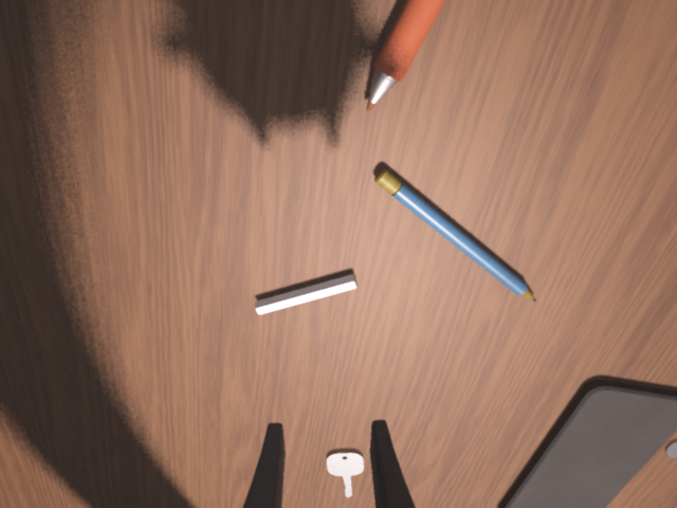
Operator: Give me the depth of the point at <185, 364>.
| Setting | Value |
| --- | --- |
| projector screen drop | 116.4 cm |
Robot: 27.1 cm
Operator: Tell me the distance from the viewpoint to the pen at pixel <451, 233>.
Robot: 21.6 cm
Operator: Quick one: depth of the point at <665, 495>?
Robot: 34.4 cm
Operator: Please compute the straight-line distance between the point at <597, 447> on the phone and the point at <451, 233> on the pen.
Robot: 20.5 cm
